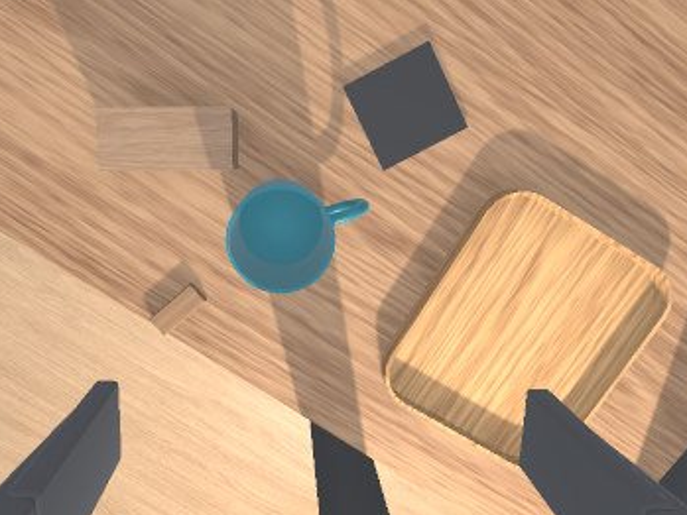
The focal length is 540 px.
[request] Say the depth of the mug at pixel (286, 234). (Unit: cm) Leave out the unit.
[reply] 51.8
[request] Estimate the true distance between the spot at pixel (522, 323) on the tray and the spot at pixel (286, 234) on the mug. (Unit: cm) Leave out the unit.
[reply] 25.4
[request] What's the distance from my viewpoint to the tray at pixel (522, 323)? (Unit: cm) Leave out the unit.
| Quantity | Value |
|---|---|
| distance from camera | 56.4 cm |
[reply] 56.4
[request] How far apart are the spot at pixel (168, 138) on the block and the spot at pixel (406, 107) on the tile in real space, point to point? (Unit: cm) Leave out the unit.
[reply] 22
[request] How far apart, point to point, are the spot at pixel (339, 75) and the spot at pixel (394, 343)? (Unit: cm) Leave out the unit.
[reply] 26.4
